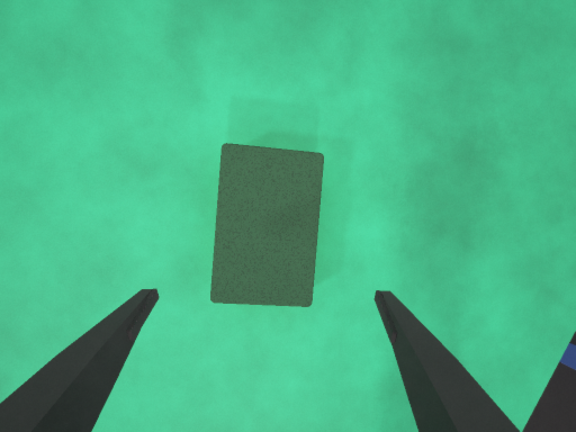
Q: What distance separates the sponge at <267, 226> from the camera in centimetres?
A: I'd estimate 18.4 centimeters.
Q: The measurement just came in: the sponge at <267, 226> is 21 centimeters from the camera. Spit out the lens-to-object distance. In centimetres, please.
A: The camera is 21 centimeters from the sponge at <267, 226>.
